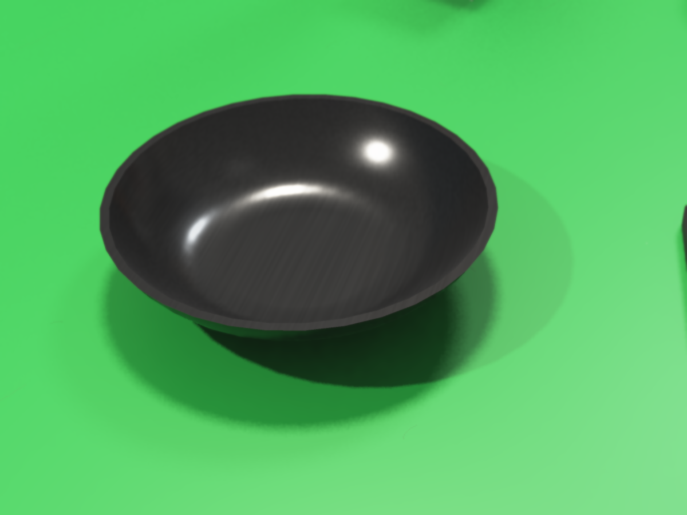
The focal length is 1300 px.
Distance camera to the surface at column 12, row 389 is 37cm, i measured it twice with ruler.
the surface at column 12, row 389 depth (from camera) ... 37cm
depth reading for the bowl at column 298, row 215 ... 42.5cm
